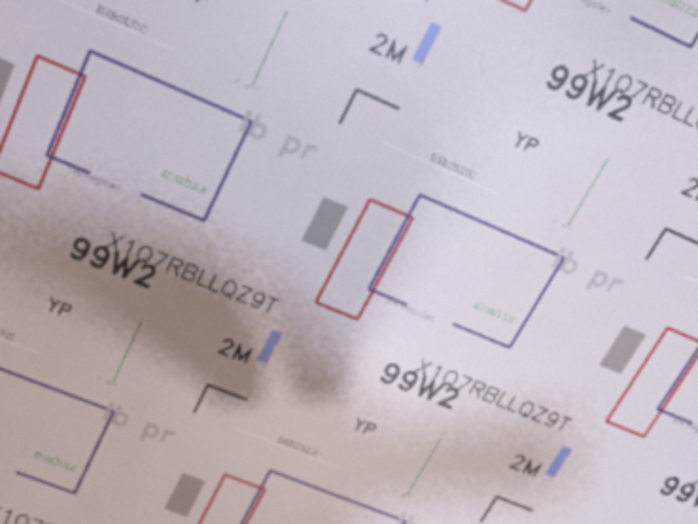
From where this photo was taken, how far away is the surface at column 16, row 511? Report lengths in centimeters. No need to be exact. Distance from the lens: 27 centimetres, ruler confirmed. 27 centimetres
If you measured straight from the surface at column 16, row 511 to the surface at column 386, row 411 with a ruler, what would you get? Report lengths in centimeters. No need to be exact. 9 centimetres
